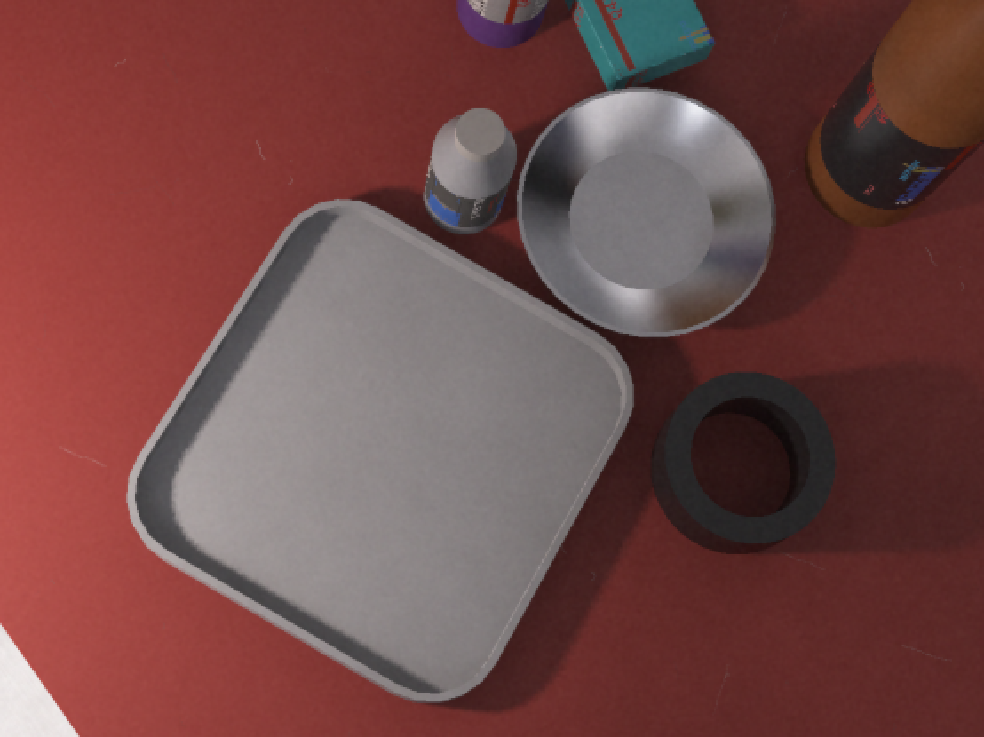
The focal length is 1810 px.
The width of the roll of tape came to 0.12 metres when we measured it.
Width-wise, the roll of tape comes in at 0.12 metres.
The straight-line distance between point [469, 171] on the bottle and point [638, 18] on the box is 0.205 metres.
